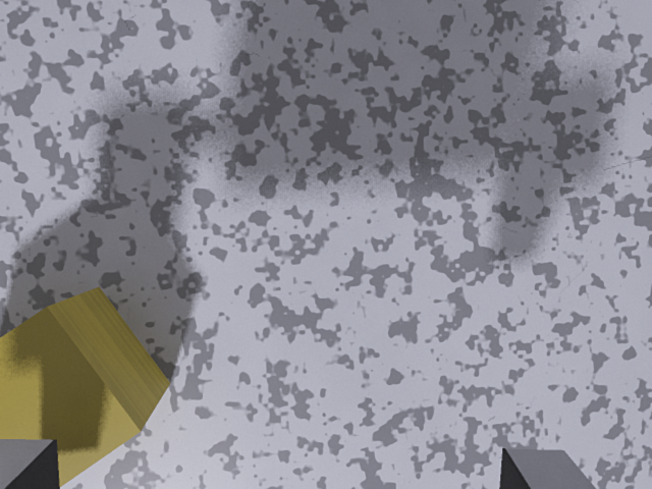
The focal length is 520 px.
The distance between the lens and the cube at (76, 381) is 14 cm.
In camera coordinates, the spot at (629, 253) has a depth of 20 cm.
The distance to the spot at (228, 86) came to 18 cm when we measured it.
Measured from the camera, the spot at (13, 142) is 17 cm away.
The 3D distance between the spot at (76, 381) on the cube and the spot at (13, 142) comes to 9 cm.
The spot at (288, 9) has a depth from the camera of 18 cm.
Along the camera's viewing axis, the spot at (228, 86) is 18 cm out.
